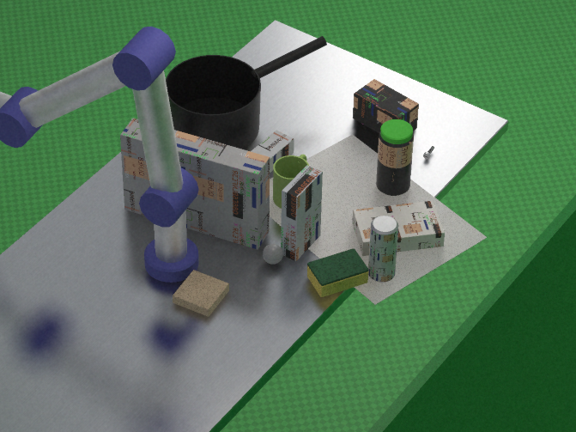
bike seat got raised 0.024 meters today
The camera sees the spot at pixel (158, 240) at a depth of 3.67 meters.
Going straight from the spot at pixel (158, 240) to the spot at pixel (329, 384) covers 1.16 meters.
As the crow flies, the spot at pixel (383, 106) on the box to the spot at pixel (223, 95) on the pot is 0.36 meters.
